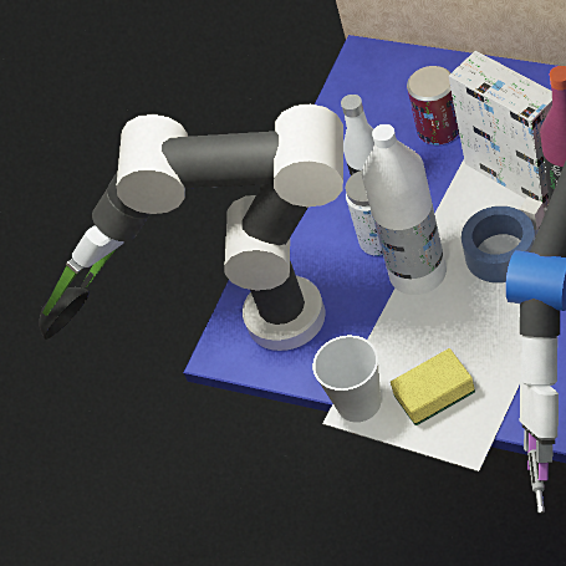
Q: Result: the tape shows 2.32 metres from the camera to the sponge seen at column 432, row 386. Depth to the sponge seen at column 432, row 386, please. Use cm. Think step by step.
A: Distance ≈ 232.0 cm (from the question)
No estimate is needed, so the answer is 232.0 cm.
